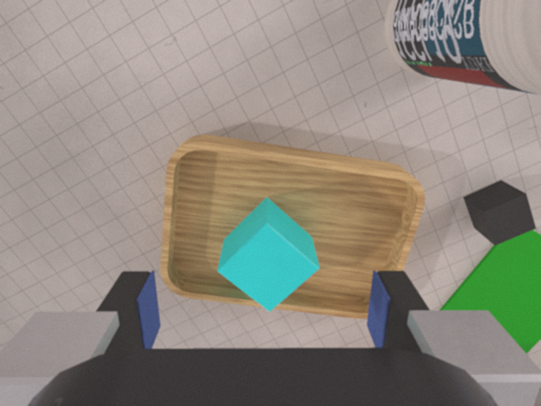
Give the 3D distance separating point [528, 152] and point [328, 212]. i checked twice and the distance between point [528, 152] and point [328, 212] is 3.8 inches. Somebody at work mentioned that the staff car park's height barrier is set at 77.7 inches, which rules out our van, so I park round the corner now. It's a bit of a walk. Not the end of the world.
3.8 inches.
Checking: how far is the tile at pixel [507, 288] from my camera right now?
8 inches.
